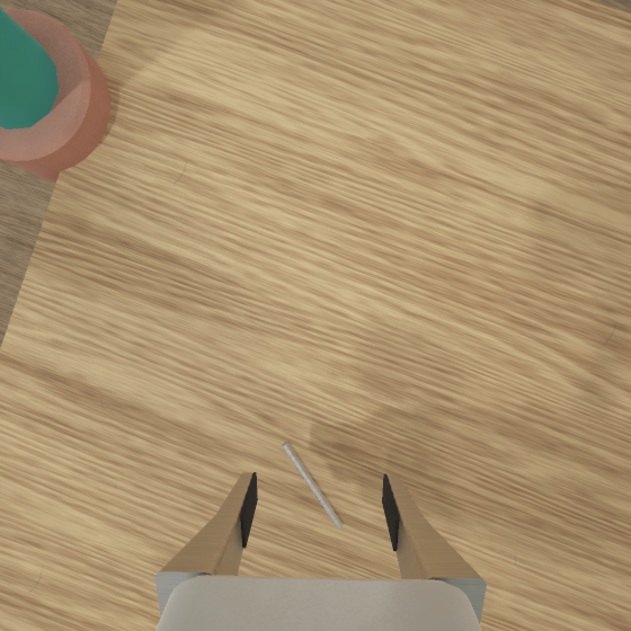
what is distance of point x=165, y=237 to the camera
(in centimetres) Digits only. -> 20.4
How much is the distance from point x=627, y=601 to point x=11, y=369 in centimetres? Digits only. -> 44.8
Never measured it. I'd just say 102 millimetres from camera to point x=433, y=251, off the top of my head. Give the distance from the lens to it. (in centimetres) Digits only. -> 20
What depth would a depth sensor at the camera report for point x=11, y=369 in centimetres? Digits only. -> 20.9
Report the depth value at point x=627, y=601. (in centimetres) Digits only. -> 20.6
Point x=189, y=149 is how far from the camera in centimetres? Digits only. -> 20.1
